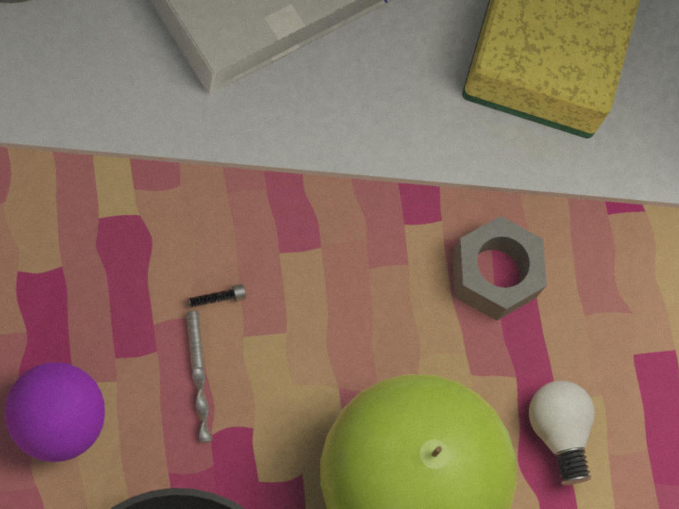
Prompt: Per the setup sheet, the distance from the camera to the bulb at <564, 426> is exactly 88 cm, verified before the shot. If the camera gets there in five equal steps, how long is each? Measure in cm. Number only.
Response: 17.6

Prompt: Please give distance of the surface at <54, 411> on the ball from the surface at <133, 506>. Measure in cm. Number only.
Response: 5.8

